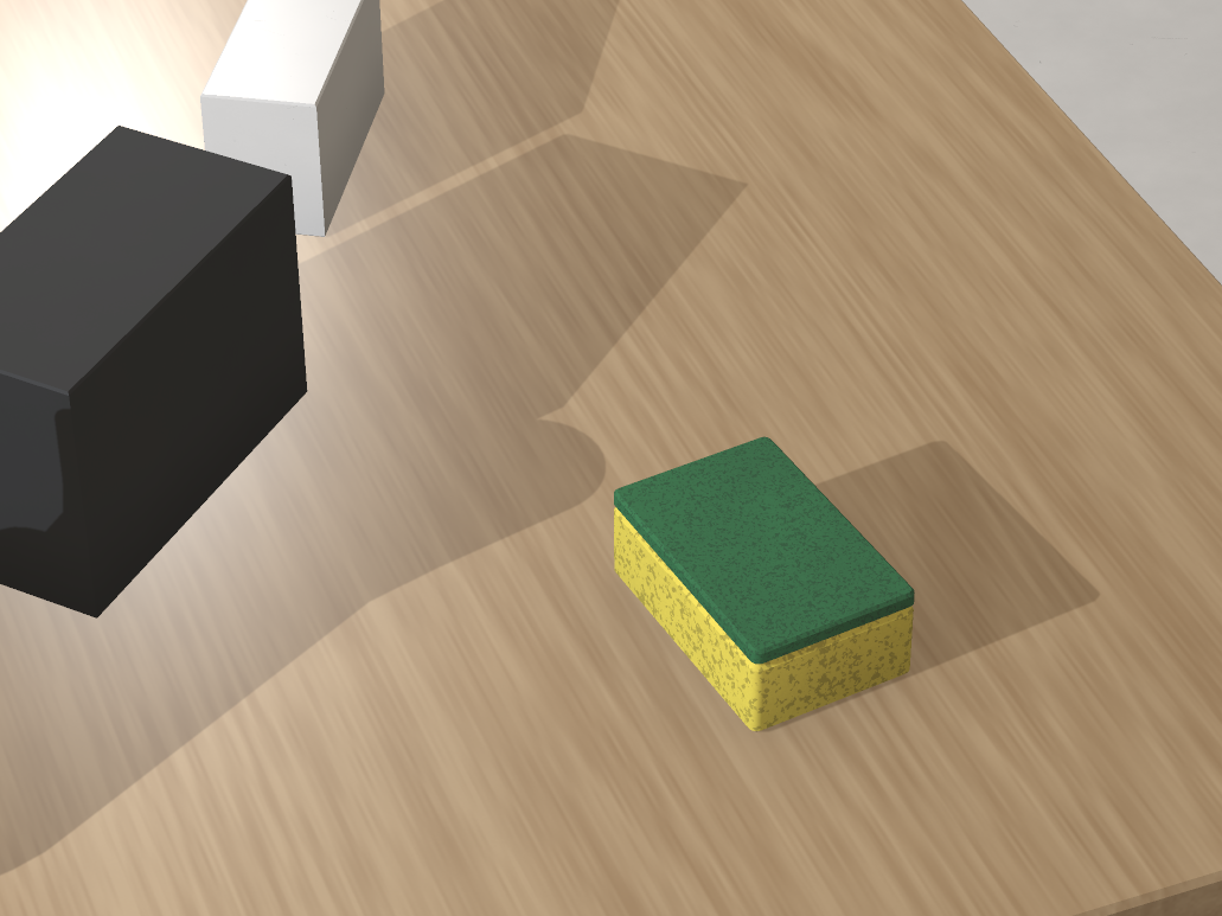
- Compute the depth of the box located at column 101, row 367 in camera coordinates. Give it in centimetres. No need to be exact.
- 106 cm
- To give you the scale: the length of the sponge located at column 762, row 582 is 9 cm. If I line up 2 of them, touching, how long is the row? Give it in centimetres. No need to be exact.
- 18 cm
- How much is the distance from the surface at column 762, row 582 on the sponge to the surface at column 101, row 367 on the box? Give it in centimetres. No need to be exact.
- 20 cm
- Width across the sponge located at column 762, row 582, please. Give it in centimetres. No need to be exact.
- 6 cm
